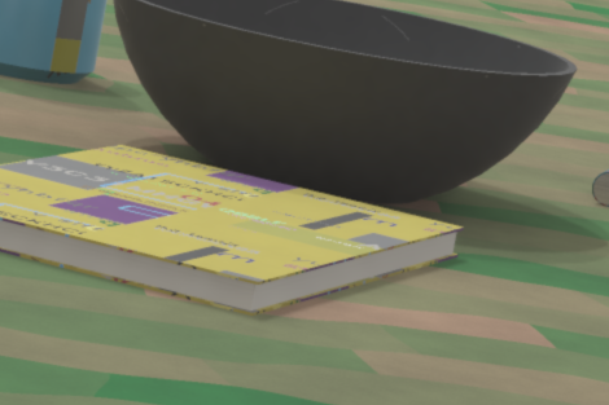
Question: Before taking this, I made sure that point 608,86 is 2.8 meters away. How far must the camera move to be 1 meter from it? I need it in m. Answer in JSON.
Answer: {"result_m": 1.8}

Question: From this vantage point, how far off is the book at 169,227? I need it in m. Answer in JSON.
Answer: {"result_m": 1.77}

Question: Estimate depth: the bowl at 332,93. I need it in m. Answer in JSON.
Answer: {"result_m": 1.98}

